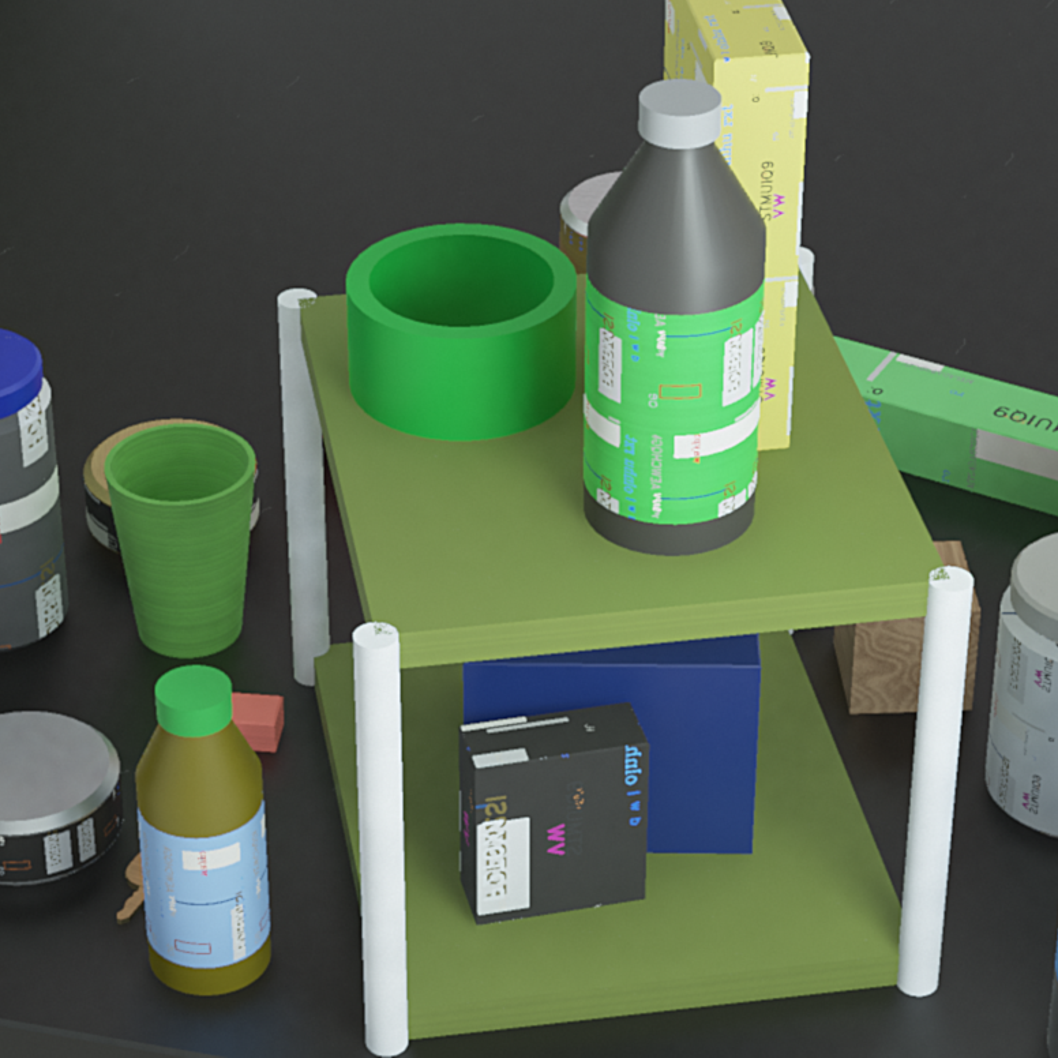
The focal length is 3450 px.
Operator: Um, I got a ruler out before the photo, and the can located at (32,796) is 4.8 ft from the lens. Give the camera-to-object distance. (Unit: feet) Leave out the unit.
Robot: 4.8
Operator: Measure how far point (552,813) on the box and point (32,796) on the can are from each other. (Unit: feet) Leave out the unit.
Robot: 0.8
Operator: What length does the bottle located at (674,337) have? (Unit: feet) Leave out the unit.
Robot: 0.6
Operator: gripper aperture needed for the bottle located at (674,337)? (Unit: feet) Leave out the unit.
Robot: 0.2
